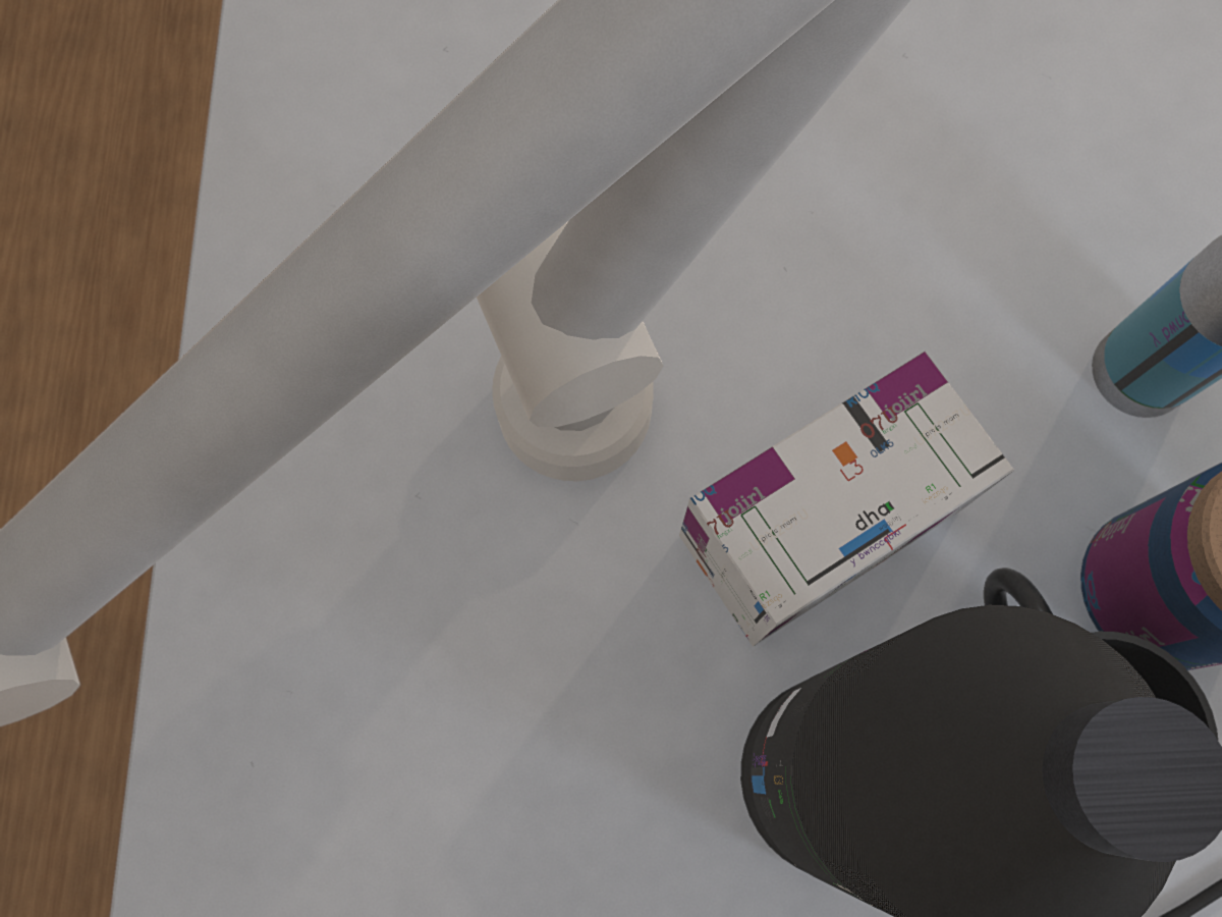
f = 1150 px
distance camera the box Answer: 470 millimetres.
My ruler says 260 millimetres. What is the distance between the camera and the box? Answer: 260 millimetres.
